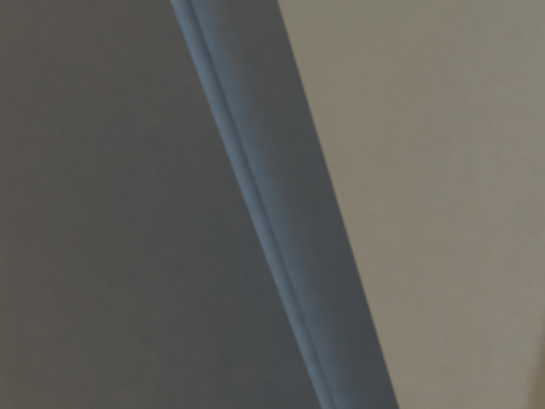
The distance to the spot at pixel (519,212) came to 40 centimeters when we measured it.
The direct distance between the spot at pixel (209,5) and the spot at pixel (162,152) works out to 4 centimeters.
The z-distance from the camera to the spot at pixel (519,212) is 40 centimeters.
